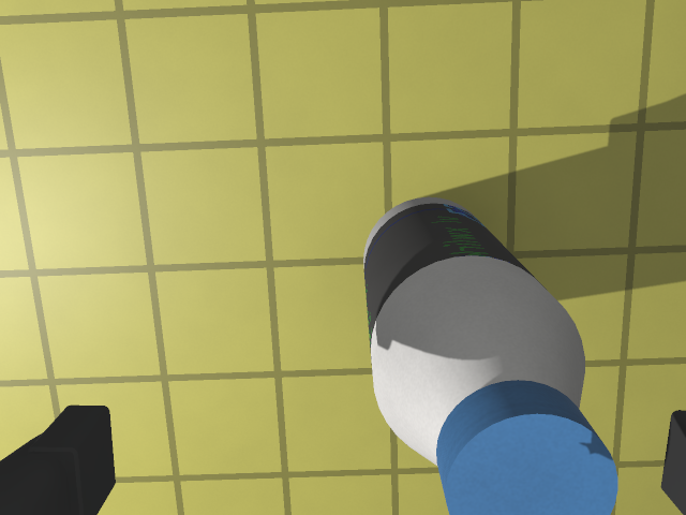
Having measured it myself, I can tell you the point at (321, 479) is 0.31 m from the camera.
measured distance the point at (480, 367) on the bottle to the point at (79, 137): 0.21 m
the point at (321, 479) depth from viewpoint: 0.31 m
